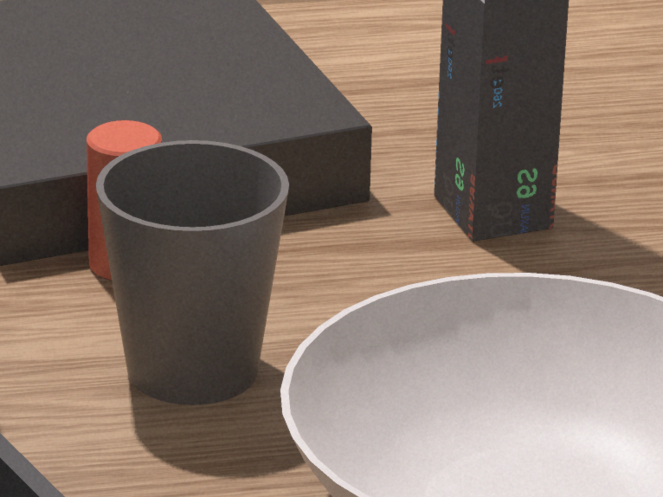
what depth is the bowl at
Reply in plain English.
118.9 centimeters or so.
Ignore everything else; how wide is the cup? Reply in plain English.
Something like 6.6 centimeters.
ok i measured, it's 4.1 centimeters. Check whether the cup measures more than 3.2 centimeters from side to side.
yep
